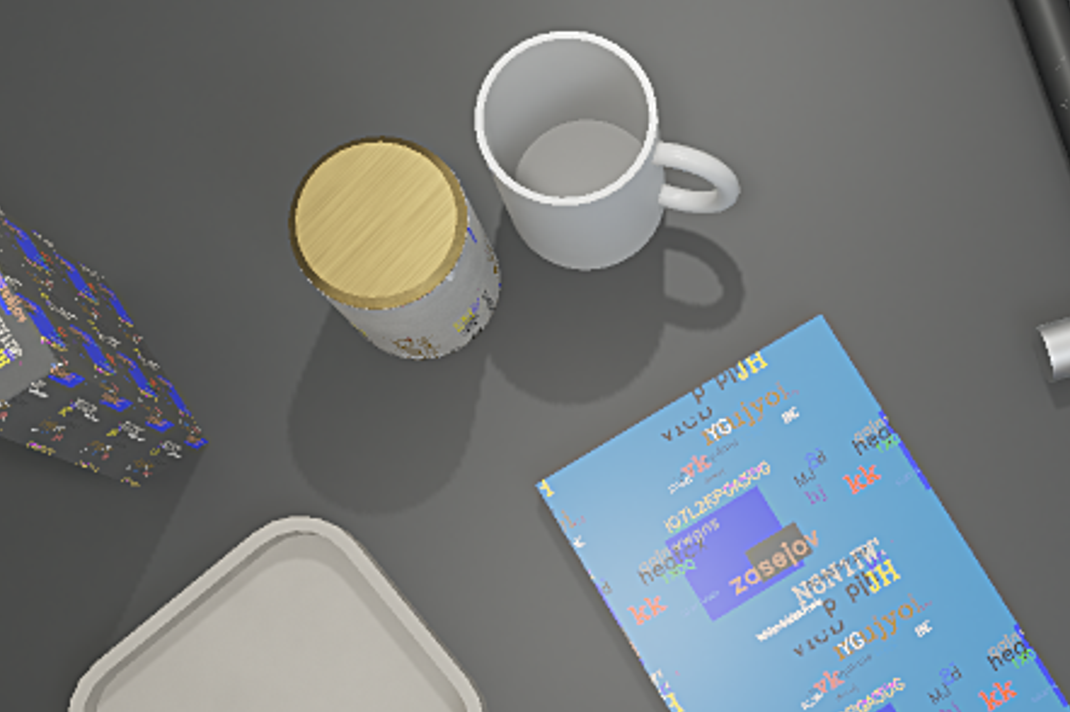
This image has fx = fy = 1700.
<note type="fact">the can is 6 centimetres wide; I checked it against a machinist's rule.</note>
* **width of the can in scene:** 6 centimetres
